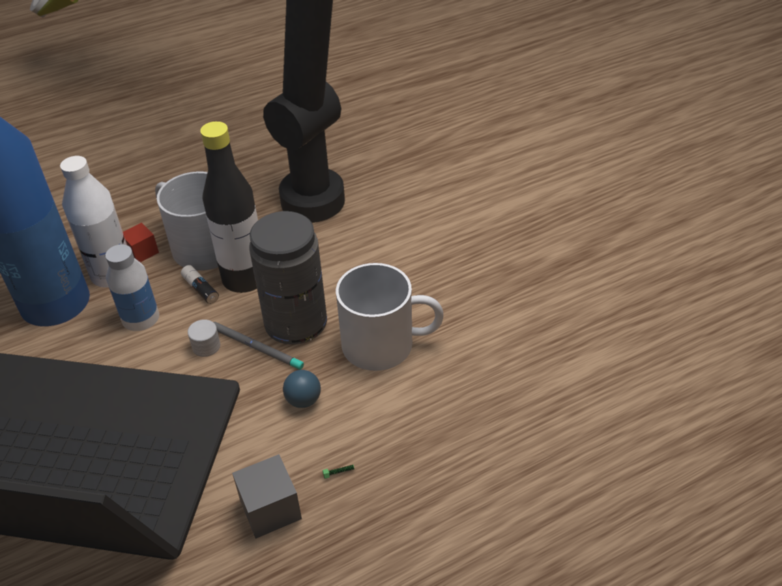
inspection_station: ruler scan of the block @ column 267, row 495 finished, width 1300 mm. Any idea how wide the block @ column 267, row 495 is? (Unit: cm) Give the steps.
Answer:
1300 mm can't be right, so I'll go by the picture.
Distance ~ 85.2 cm
Edges: (242, 506), (293, 486)
Size in the image = sqrt((293 - 242)**2 + (506 - 486)**2) = 55 px
Focal length ~ 870 px
Real size = distance * size in the image / focal length = 85.2 * 55 / 870 = 5.4 cm
